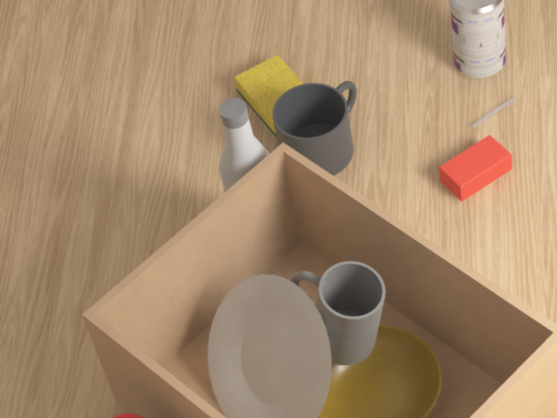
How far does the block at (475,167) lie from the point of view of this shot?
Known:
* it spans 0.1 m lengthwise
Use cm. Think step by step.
Real span ≈ 10.0 cm (your figure)
Opposite edges: (446, 187), (505, 148)
Span in the image = √((505 − 446)² + (187 − 148)²) = 71 px
Focal length ≈ 1690 px
Distance from the camera = focal length × real span ÷ span in the image = 1690 × 10.0 ÷ 71 = 238.0 cm
